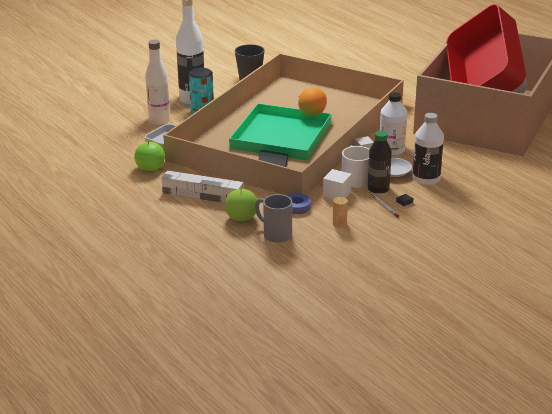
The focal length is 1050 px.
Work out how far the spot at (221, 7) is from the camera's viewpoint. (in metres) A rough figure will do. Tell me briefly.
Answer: The z-distance from the camera to the spot at (221, 7) is 3.6 m.
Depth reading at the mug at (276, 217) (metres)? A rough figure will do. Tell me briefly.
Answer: The camera is separated from the mug at (276, 217) by 2.3 m.
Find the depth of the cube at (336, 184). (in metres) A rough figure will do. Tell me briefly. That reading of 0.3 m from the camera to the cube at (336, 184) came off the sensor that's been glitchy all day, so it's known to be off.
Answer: The range from the camera to the cube at (336, 184) is 2.5 m.
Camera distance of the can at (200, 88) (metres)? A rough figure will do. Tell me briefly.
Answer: The camera is separated from the can at (200, 88) by 2.9 m.
